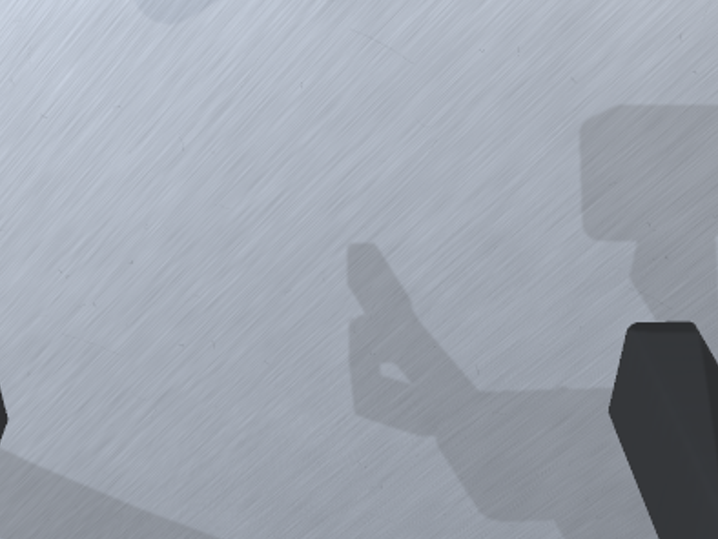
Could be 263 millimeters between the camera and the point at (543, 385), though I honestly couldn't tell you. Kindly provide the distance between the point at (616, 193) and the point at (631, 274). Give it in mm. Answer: 45 millimeters.
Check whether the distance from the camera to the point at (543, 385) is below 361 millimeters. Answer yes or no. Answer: No.
